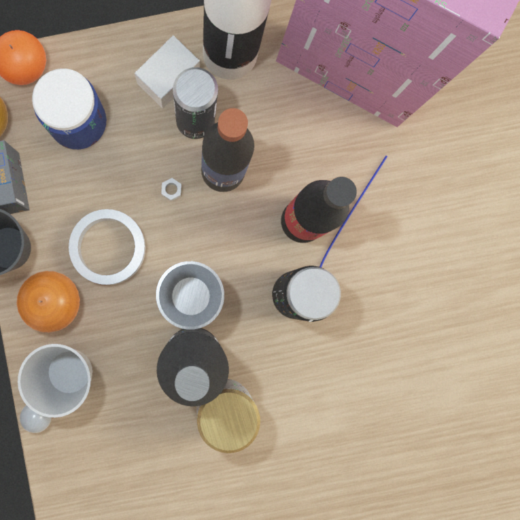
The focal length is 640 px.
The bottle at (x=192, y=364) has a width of 2.9 inches.
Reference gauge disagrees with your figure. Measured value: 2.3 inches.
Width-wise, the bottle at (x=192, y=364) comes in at 2.3 inches.
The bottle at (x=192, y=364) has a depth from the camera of 18.1 inches.
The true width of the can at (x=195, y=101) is 1.5 inches.
